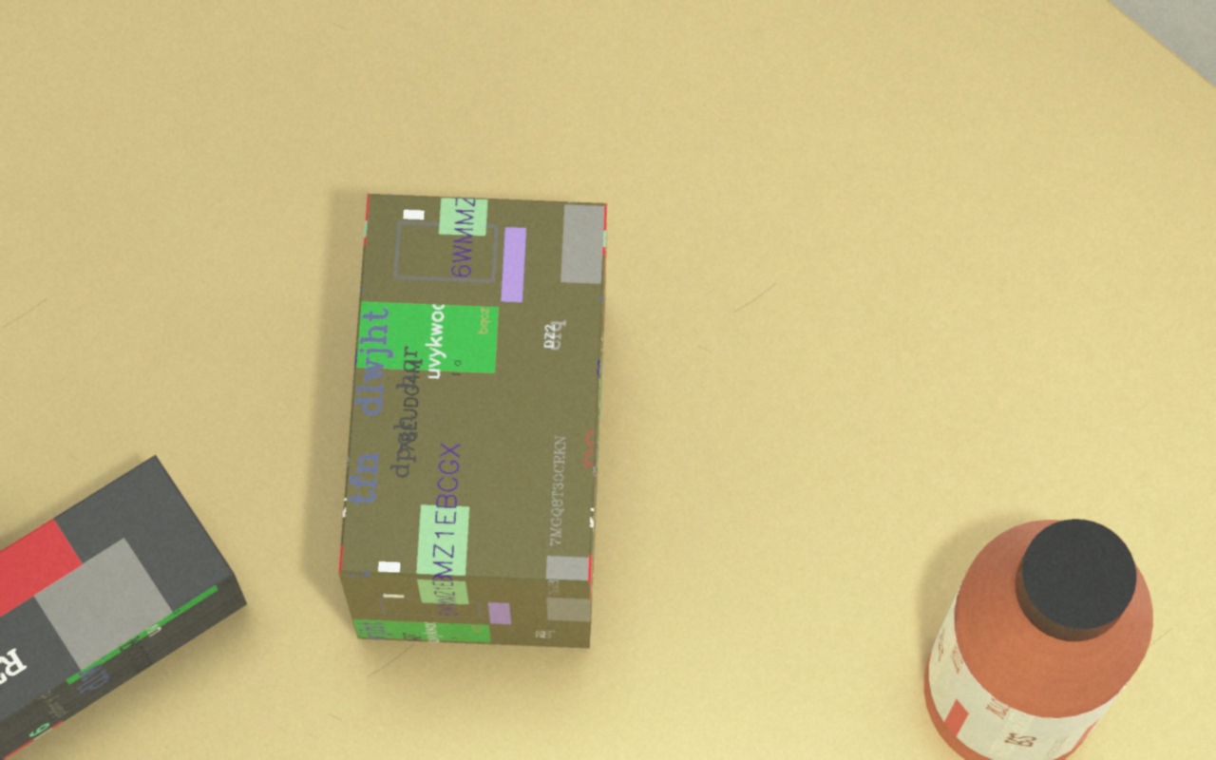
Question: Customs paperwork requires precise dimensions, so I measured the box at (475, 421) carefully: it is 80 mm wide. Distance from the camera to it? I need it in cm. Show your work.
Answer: Actual size ~ 8.0 cm (as stated)
Opposite edges: (351, 415), (598, 426)
Apparent size = sqrt((598 - 351)**2 + (426 - 415)**2) = 247 px
Focal length ~ 2830 px
Depth = focal length * actual size / apparent size = 2830 * 8.0 / 247 = 91.7 cm
